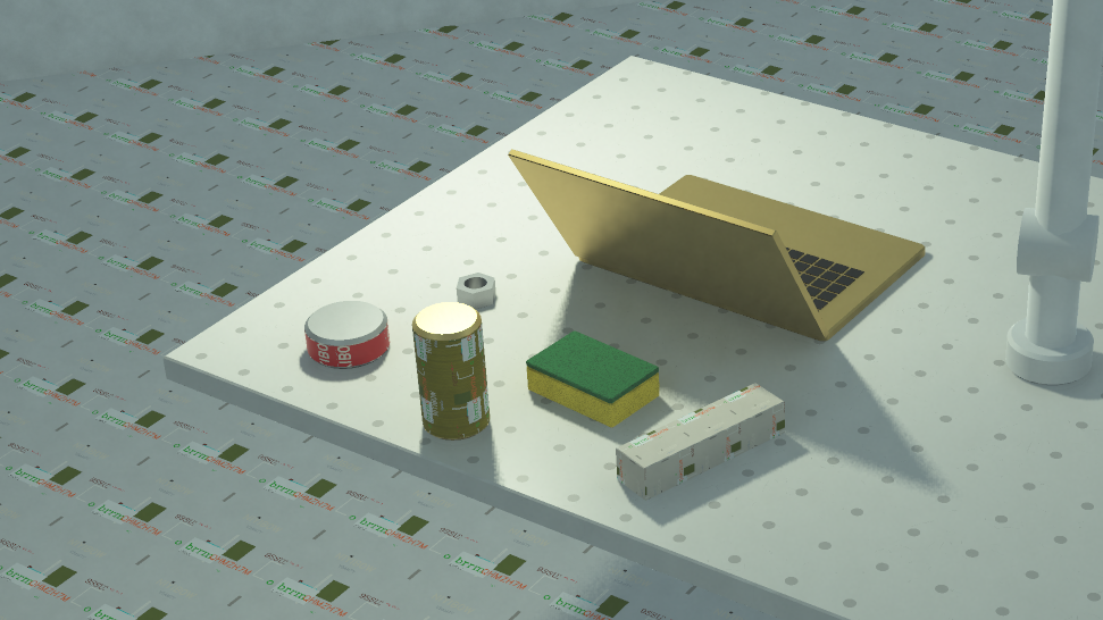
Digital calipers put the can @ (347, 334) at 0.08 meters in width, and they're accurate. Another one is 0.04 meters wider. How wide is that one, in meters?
0.12 meters
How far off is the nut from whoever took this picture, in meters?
approximately 2.19 meters
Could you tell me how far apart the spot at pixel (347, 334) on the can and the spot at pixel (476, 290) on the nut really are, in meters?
approximately 0.16 meters
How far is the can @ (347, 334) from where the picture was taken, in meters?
approximately 2.09 meters
